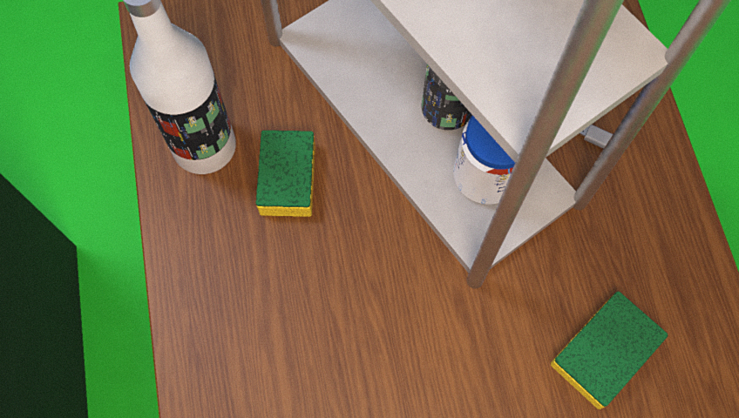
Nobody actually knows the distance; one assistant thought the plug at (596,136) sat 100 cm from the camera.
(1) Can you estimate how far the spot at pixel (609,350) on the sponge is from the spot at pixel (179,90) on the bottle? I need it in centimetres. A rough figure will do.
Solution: The distance is about 51 cm.
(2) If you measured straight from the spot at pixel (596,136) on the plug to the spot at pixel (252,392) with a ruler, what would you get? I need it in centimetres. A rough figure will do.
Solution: Somewhere around 49 cm.
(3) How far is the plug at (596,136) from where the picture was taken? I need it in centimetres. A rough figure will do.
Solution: That's 96 cm.
